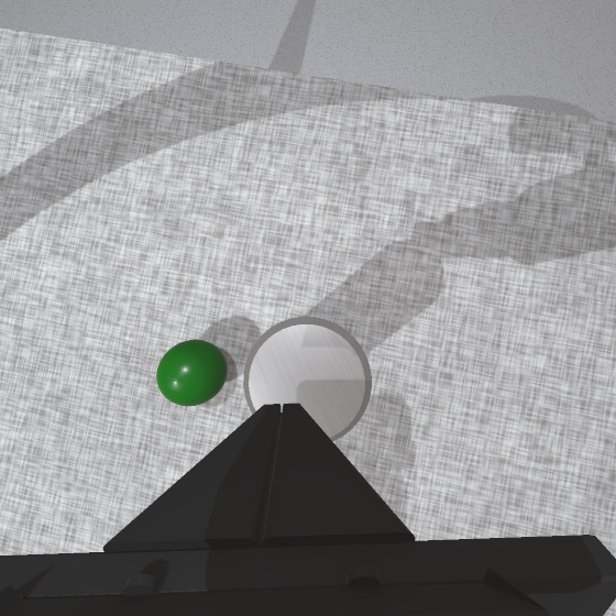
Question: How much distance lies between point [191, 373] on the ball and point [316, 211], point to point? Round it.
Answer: ~18 cm

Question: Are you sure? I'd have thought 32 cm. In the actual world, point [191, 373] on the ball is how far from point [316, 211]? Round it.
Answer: ~18 cm

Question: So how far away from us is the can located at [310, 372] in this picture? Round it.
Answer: ~13 cm

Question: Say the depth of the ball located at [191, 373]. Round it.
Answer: ~20 cm

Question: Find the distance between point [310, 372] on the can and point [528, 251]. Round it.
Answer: ~25 cm

